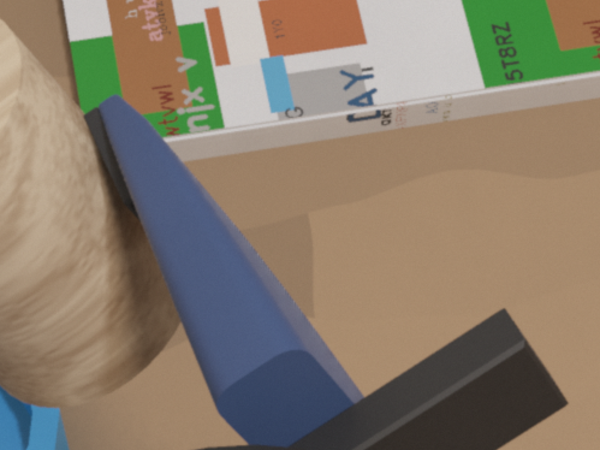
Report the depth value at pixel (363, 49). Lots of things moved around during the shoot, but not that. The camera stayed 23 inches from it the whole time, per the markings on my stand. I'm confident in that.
23 inches
